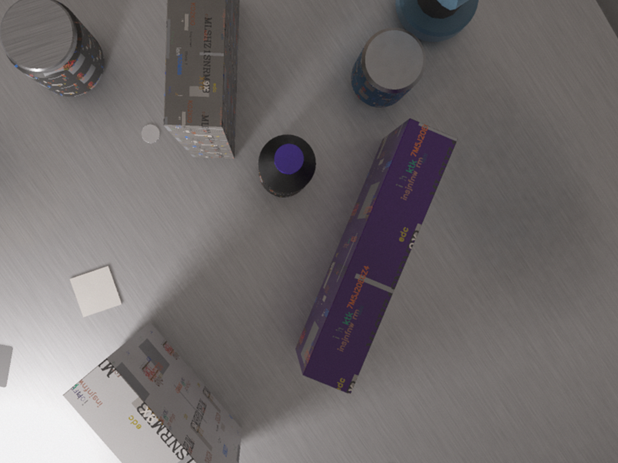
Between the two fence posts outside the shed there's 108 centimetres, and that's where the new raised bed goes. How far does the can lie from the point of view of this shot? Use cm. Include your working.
Real size ≈ 7.1 cm
Endpoints: (364, 44), (409, 89)
Size in pixels = √((409 − 364)² + (89 − 44)²) = 64 px
Focal length ≈ 780 px
Depth = focal length × real size ÷ size in pixels = 780 × 7.1 ÷ 64 = 86.5 cm
